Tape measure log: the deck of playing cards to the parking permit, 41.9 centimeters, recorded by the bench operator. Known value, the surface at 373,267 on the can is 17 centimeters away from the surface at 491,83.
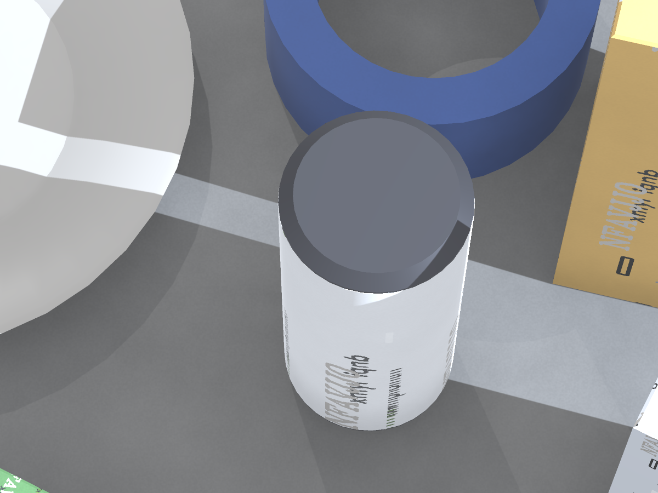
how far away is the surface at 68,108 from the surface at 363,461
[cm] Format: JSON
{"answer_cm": 19.6}
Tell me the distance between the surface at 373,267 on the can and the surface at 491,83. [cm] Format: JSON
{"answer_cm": 17}
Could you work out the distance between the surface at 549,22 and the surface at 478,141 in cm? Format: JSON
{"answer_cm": 5.6}
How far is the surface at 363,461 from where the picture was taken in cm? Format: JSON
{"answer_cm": 104}
